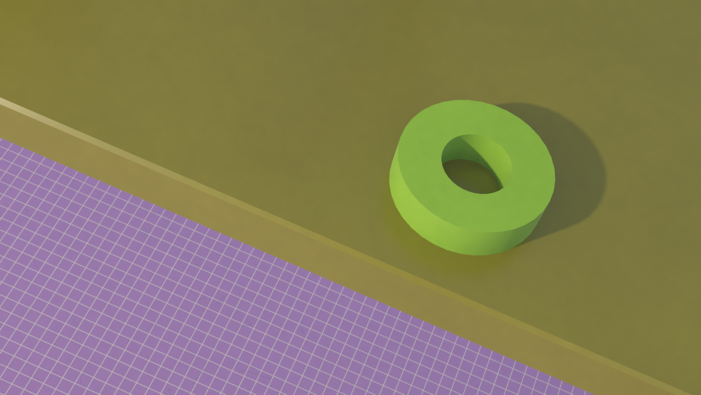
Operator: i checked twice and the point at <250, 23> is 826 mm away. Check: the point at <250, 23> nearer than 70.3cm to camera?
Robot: No
